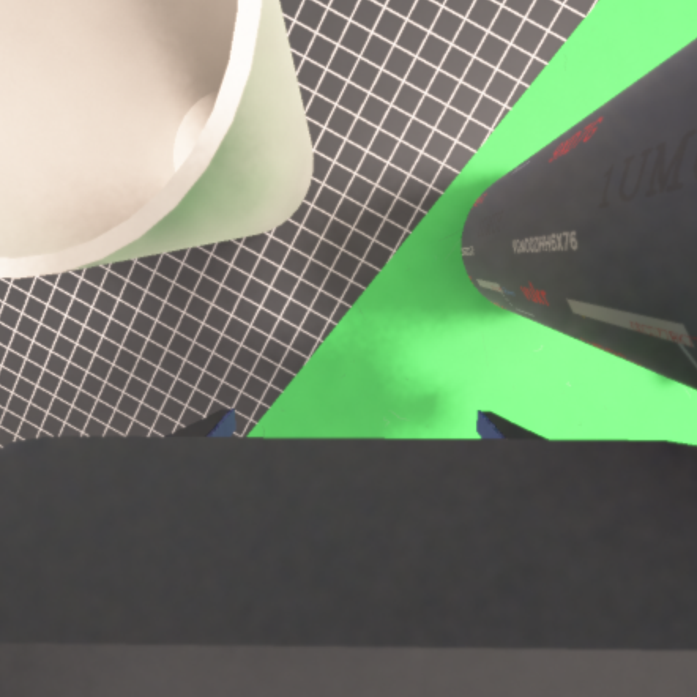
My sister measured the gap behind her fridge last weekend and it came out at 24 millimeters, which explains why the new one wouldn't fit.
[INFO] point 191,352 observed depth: 163 millimeters.
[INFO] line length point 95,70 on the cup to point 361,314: 114 millimeters.
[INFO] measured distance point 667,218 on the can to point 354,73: 134 millimeters.
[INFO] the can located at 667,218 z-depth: 36 millimeters.
